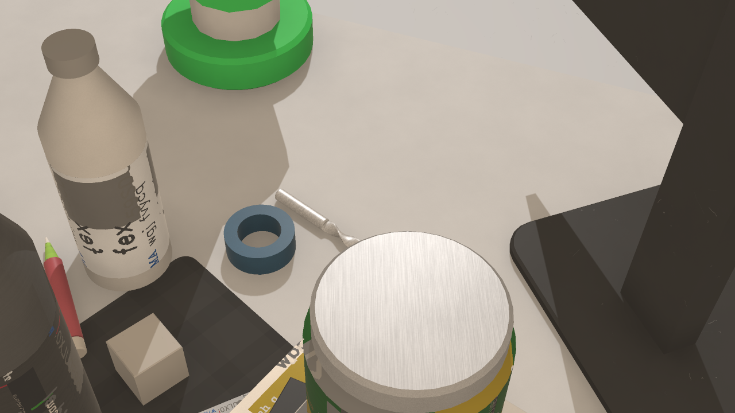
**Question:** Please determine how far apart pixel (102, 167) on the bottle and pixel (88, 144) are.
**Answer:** 1.9 centimeters.

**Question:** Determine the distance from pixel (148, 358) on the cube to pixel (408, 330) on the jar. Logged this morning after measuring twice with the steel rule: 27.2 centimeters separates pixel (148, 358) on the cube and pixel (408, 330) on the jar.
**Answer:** 27.2 centimeters.

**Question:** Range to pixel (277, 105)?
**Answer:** 76.4 centimeters.

